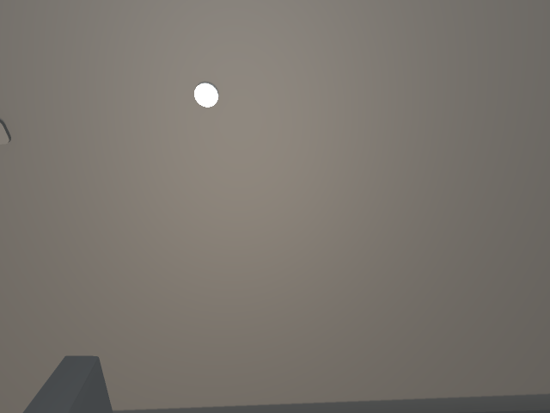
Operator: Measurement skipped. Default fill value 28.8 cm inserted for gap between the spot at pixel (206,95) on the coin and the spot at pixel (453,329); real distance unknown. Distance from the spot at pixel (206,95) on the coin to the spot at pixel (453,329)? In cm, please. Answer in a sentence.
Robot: Between the spot at pixel (206,95) on the coin and the spot at pixel (453,329), the distance is 38.3 cm.
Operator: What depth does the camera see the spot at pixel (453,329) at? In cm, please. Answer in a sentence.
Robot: The depth at the spot at pixel (453,329) is 48.6 cm.
